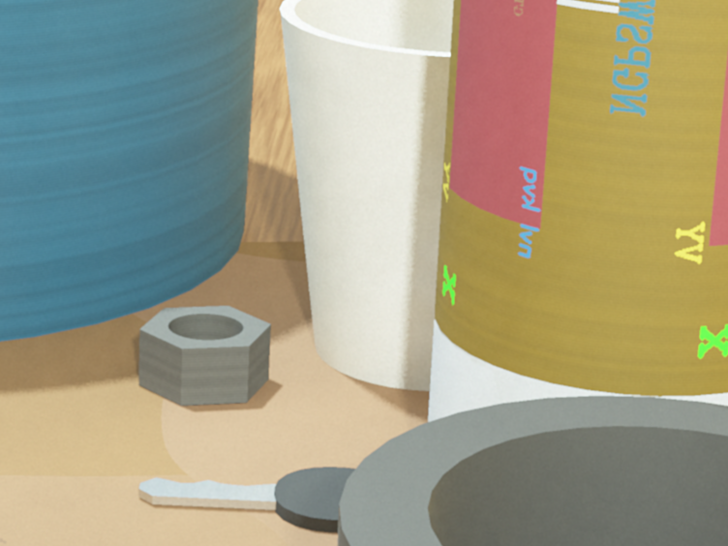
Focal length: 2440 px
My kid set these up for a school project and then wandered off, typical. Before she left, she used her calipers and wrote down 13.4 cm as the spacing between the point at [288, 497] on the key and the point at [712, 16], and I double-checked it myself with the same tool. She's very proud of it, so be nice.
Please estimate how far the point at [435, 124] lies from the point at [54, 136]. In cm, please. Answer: 9.4
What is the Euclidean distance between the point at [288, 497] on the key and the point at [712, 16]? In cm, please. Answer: 13.4
